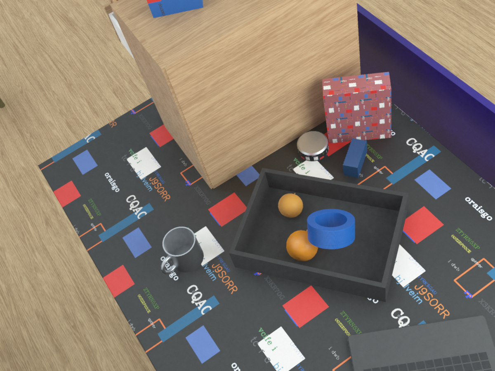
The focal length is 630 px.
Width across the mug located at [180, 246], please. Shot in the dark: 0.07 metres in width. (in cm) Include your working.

Depth ≈ 159.9 cm
Endpoints: (164, 250), (202, 250)
Size in pixels = 202 - 164 = 38 px
True size = depth · size in pixels / focal length = 159.9 · 38 / 630 = 9.6 cm
